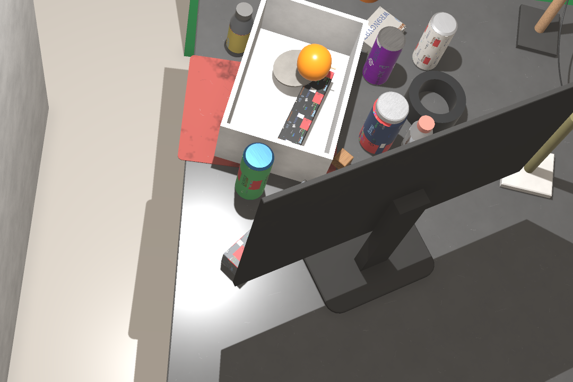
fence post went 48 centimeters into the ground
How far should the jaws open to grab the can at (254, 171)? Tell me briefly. Edge to edge, the can at (254, 171) spans 5 centimeters.
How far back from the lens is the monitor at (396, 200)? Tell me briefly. In camera coordinates, the monitor at (396, 200) has a depth of 145 centimeters.
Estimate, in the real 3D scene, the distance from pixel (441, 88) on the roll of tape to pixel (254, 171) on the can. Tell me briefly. Straight-line distance, pixel (441, 88) on the roll of tape to pixel (254, 171) on the can: 46 centimeters.
